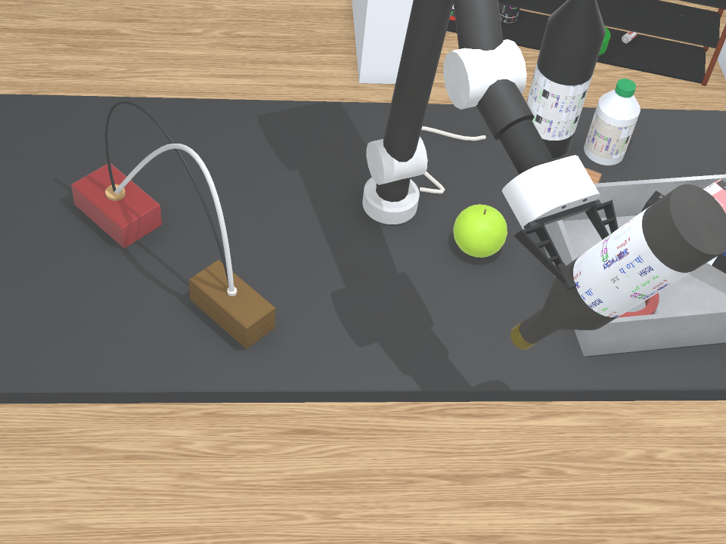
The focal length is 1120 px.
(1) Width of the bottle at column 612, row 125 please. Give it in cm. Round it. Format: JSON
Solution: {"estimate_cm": 7}
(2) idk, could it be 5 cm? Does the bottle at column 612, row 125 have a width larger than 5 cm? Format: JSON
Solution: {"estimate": true}
